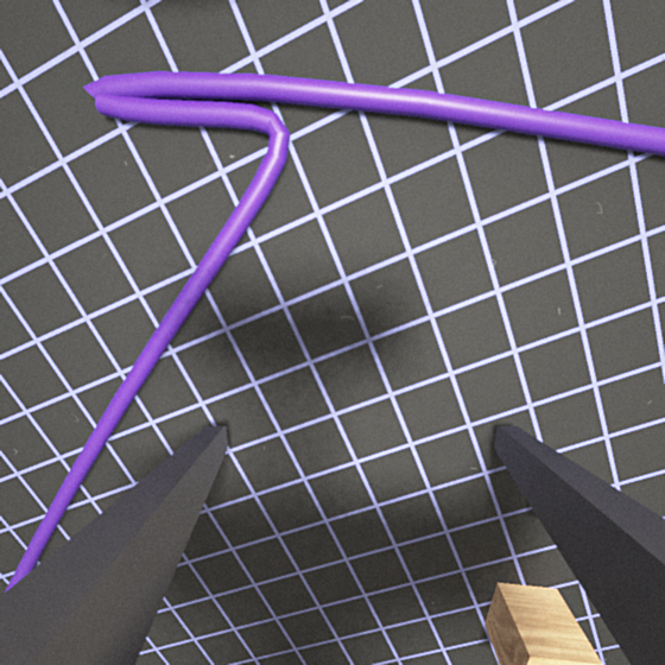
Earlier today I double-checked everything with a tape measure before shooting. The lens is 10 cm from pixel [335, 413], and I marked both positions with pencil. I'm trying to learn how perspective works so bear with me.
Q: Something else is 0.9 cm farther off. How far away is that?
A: It works out to 10.9 cm.
